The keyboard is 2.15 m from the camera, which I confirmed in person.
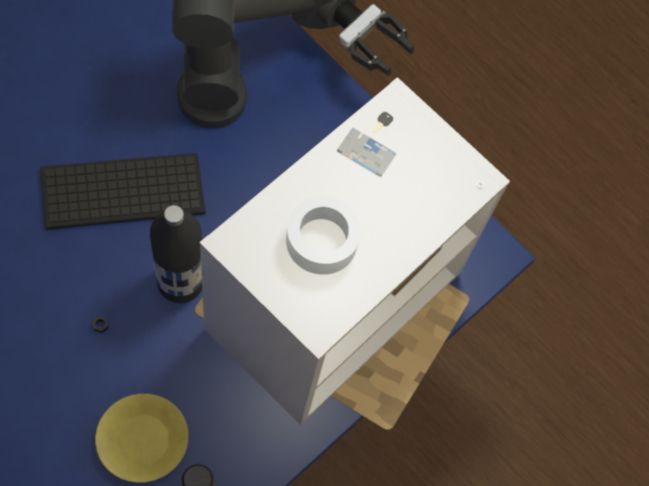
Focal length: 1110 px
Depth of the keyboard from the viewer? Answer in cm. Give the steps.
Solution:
Depth = 215.0 cm (as stated)
There's nothing to calculate: the depth is 215.0 cm.
